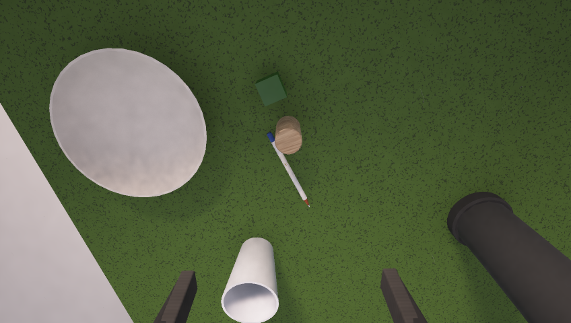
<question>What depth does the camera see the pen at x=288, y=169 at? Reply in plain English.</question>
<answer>I'd say 44.1 centimeters.</answer>
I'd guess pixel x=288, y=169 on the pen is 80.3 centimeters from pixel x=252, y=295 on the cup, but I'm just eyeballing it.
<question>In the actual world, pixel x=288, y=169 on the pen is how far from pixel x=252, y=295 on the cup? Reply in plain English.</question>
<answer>~19.8 centimeters</answer>
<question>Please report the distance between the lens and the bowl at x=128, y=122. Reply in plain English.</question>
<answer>Maybe 41.8 centimeters.</answer>
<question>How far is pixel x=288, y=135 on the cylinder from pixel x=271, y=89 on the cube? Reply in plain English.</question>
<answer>6.2 centimeters</answer>
